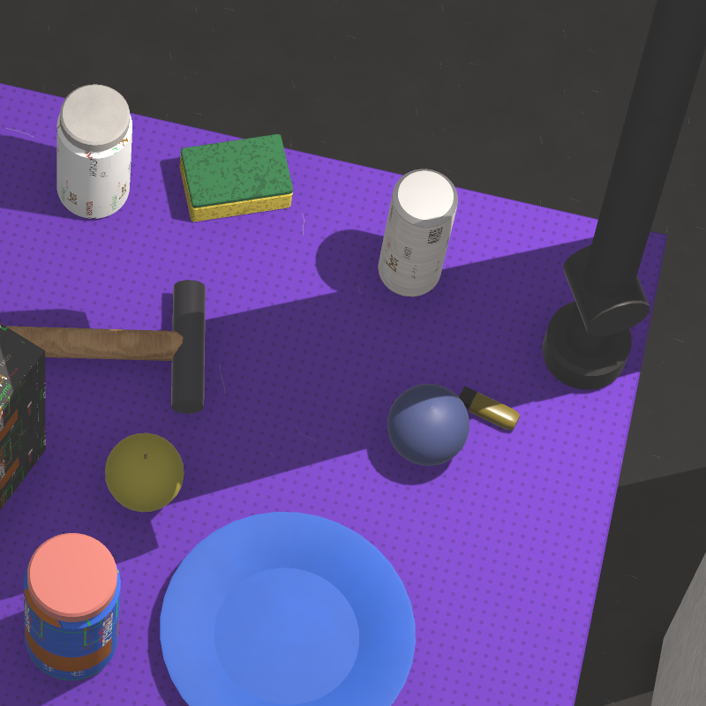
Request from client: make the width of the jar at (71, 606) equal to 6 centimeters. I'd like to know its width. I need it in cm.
Approximately 7 centimeters.
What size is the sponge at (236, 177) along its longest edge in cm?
Approximately 9 centimeters.
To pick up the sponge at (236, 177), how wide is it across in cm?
Approximately 6 centimeters.
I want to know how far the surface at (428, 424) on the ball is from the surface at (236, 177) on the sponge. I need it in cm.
Approximately 29 centimeters.
